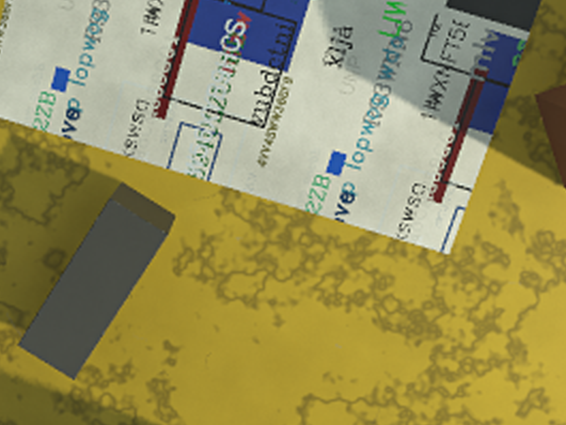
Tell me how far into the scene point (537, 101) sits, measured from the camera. Roughly 0.466 m from the viewpoint.
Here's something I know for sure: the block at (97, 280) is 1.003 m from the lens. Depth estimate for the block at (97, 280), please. It's 1.003 m.
